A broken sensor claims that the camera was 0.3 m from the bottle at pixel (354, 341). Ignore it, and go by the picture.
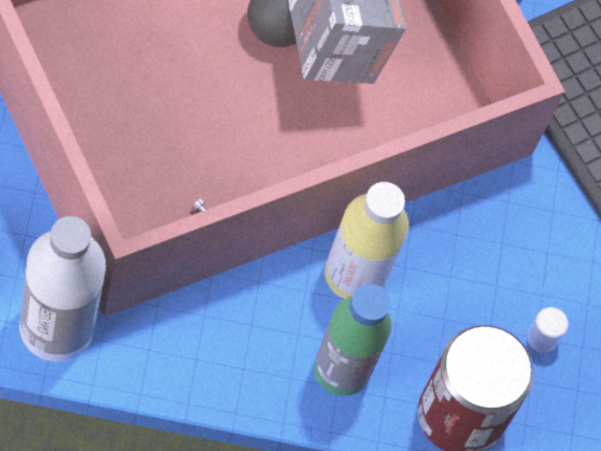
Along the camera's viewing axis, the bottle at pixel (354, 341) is 2.1 m out.
